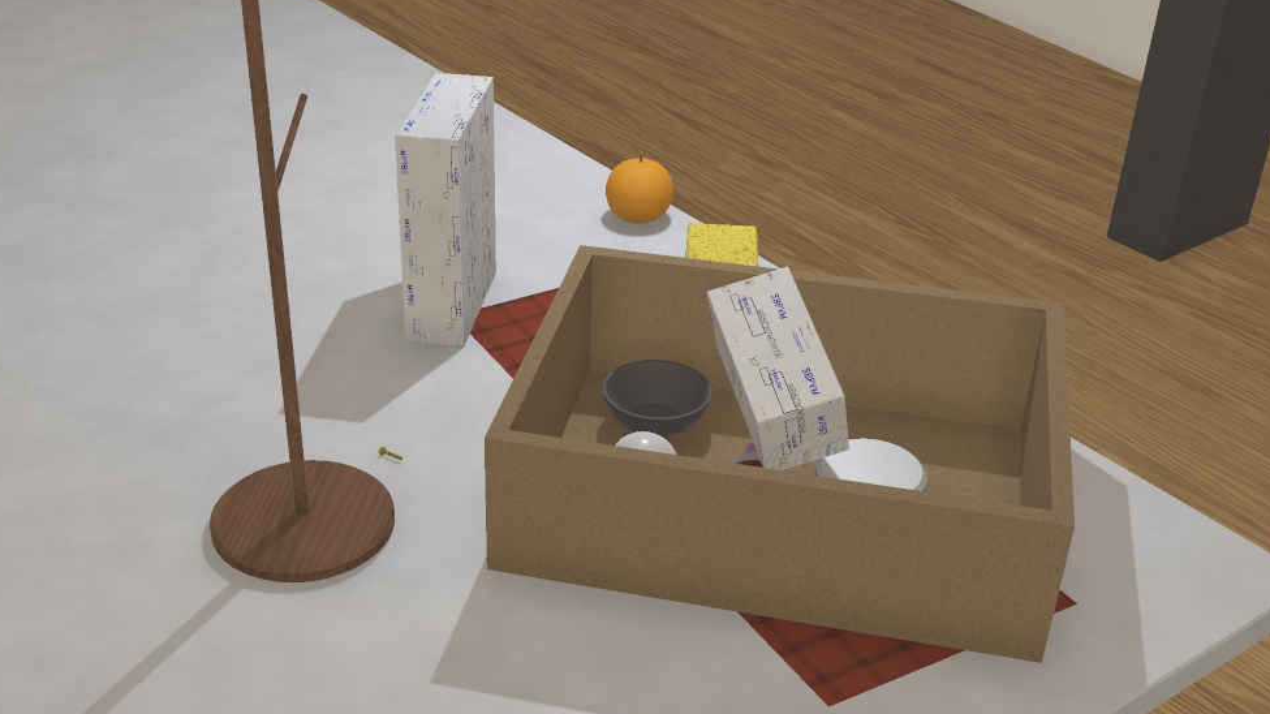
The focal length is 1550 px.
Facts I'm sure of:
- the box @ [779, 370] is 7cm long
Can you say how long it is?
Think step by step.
Physical span = 7.0 cm, as given
There's nothing to calculate: the length is 7.0 cm.
